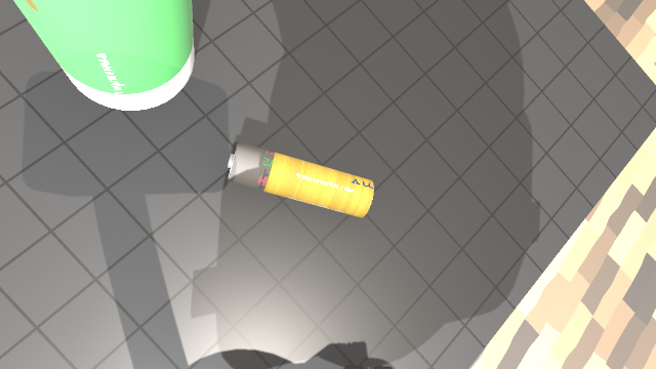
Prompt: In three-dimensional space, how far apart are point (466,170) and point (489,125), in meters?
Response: 0.024 m.

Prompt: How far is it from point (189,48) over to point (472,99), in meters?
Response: 0.118 m.

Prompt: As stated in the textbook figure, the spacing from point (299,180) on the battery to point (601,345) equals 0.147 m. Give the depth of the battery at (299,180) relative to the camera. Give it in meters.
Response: 0.15 m.

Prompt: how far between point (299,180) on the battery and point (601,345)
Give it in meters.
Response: 0.147 m.

